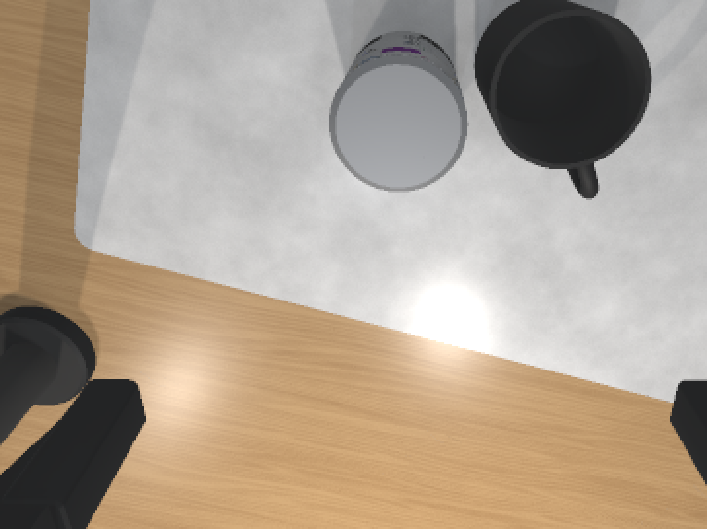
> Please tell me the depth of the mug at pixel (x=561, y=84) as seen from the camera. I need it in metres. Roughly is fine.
0.4 m
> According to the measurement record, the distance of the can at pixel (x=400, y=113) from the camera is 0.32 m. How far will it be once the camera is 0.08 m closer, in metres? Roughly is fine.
0.24 m
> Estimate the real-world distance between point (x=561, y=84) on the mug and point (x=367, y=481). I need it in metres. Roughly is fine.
0.4 m
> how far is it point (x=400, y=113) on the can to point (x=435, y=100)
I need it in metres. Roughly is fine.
0.02 m
